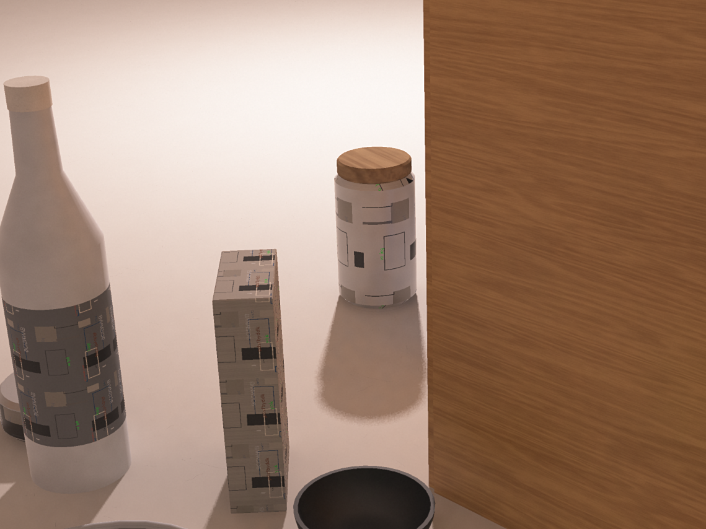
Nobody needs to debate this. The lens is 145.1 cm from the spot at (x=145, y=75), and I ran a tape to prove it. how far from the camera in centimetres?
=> 145.1
